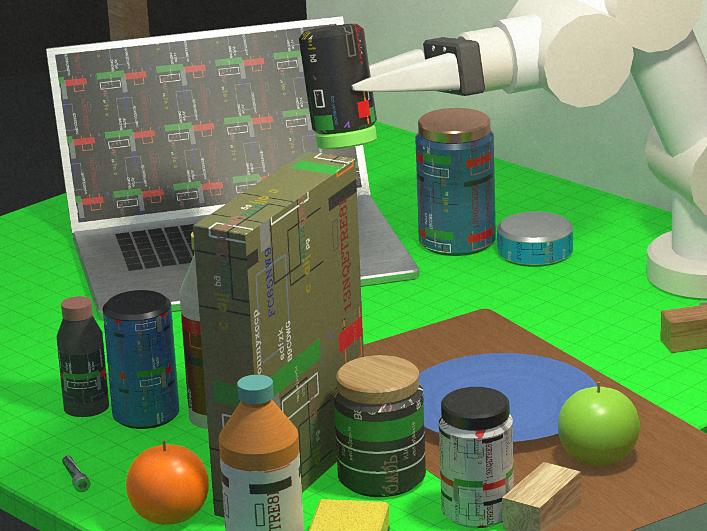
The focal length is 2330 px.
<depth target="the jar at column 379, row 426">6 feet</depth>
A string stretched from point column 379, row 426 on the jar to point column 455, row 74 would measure 1 foot.
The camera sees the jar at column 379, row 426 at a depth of 6 feet.
